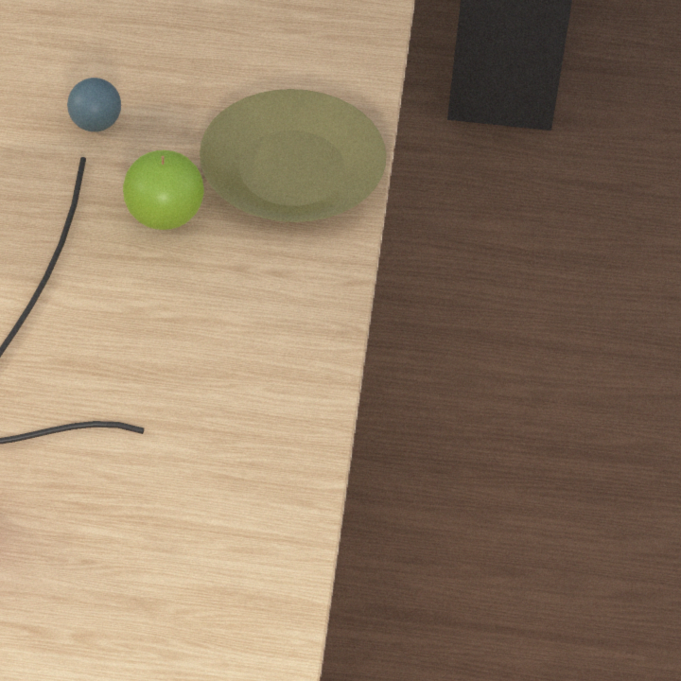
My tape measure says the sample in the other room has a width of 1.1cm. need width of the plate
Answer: roughly 19cm
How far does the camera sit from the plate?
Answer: roughly 243cm
